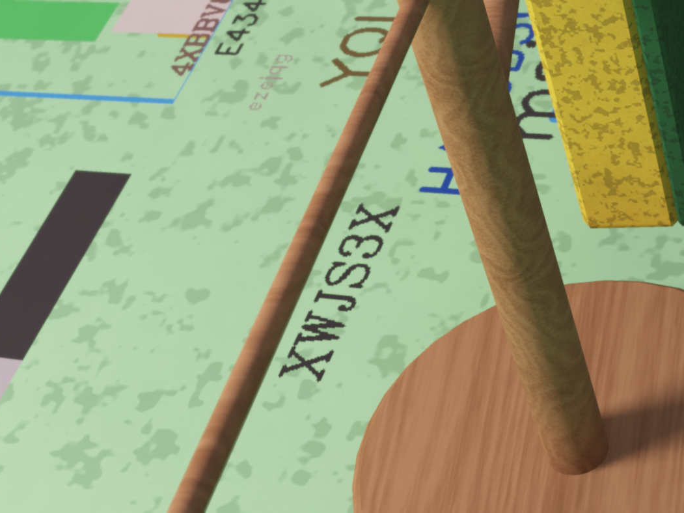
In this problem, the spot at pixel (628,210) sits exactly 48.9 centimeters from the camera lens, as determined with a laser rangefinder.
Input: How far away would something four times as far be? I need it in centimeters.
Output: 195.6 centimeters
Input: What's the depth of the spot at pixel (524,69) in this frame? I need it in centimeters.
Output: 59.6 centimeters
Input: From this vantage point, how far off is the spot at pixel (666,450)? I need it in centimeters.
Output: 46 centimeters
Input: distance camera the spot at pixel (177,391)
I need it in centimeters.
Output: 54 centimeters
